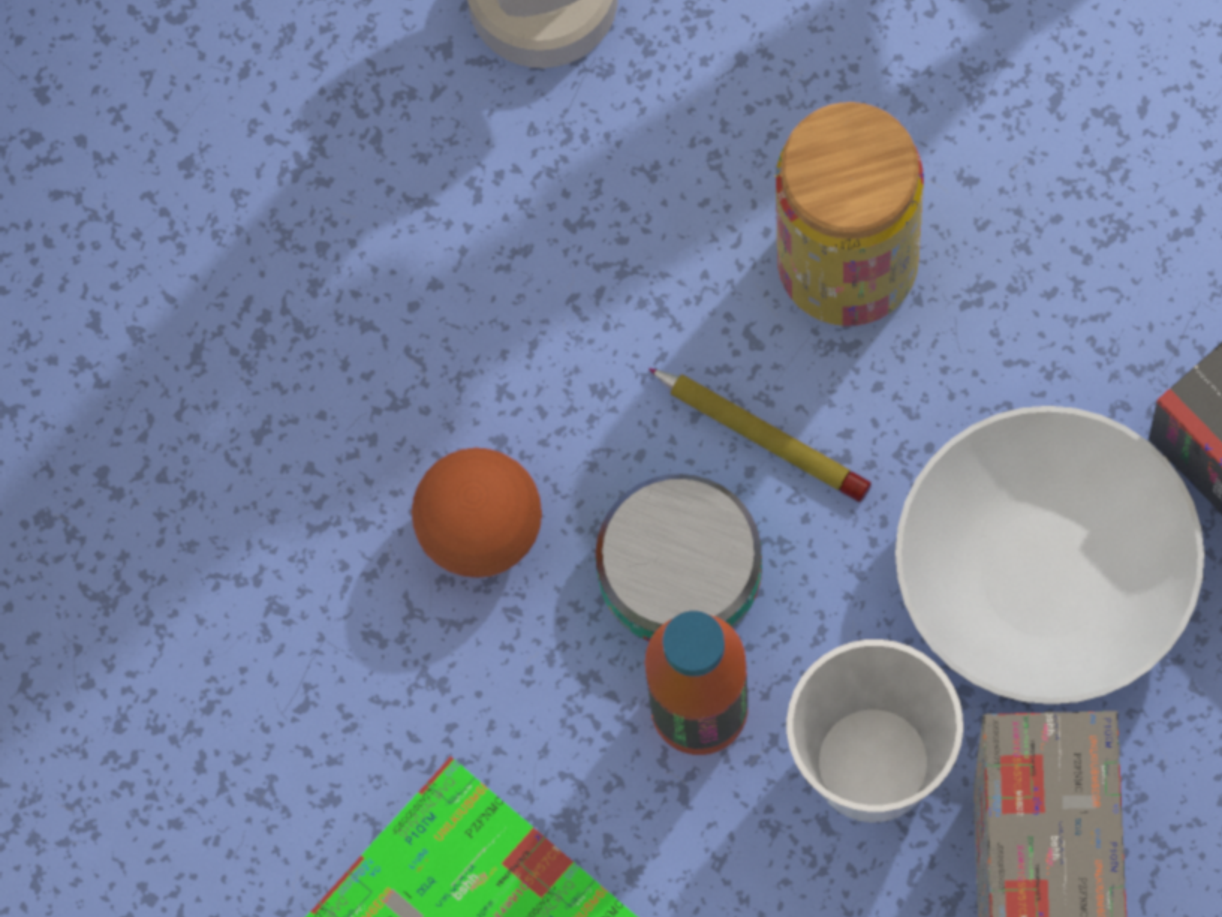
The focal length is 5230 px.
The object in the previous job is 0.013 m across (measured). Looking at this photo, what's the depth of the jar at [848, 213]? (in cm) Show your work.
Physical size ≈ 7.3 cm
Endpoints: (776, 214), (921, 214)
Size in pixels = 921 - 776 = 145 px
Distance from the camera = focal length * physical size / size in pixels = 5230 * 7.3 / 145 = 263.3 cm
